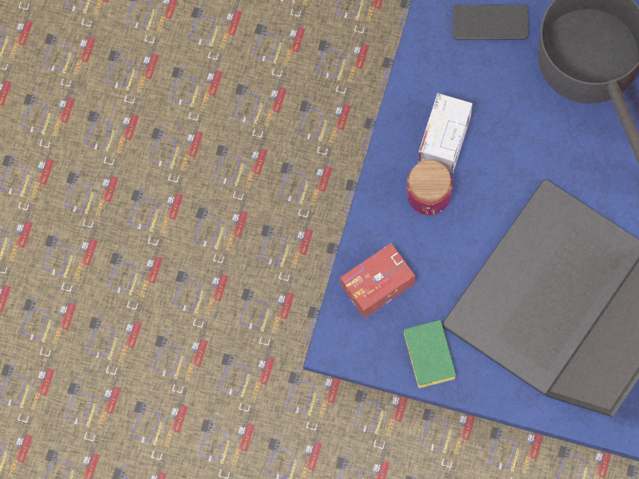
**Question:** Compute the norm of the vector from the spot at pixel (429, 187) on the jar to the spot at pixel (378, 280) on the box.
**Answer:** 0.19 m

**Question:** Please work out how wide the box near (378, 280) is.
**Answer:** 0.08 m

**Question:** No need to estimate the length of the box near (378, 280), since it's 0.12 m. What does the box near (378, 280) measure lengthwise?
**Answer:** 0.12 m

